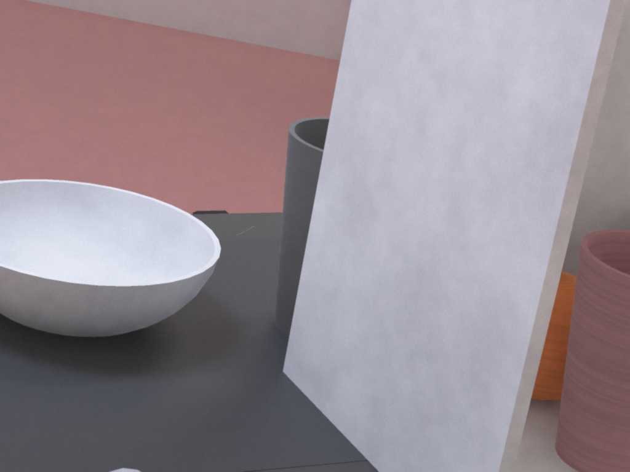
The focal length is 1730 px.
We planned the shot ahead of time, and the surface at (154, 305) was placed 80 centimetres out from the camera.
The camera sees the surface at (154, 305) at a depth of 80 centimetres.
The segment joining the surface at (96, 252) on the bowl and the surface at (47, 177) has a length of 207 centimetres.
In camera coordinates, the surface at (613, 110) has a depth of 86 centimetres.
